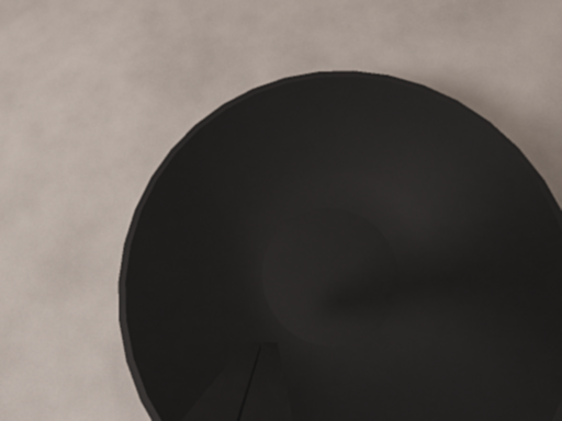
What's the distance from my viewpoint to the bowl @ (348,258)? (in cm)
About 16.7 centimeters from the camera.
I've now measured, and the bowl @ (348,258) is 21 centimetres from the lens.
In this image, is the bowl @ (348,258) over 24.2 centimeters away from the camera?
no
